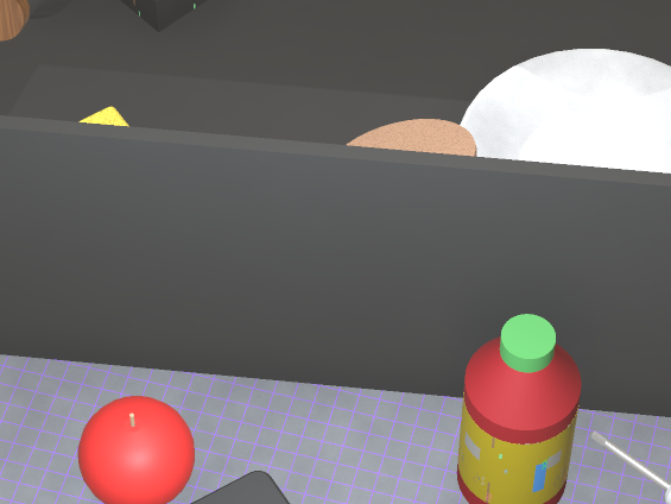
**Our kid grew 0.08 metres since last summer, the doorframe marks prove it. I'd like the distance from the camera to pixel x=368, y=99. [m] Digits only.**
1.53

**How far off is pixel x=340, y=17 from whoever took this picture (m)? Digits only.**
1.58

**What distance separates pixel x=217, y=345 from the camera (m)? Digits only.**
1.38

